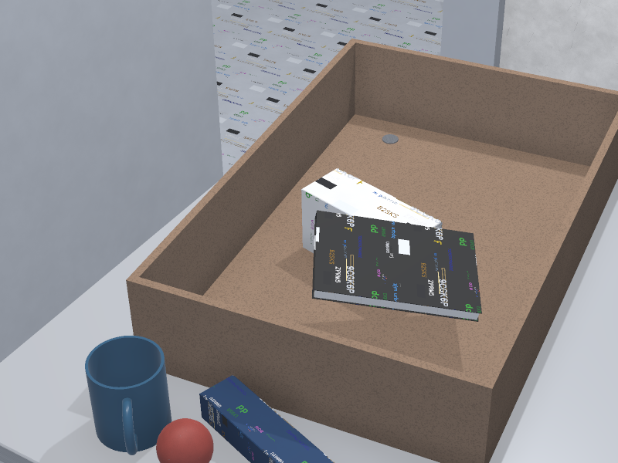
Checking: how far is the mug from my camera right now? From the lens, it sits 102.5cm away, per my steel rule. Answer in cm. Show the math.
Distance from the camera = 102.5 cm (from the question)
Answer: 102.5 cm
